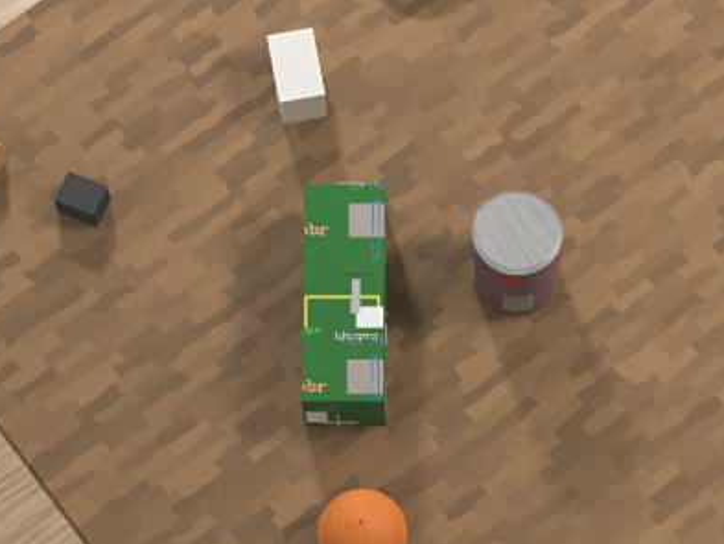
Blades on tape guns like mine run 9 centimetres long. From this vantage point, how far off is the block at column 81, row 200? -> 282 centimetres.
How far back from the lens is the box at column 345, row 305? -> 274 centimetres.
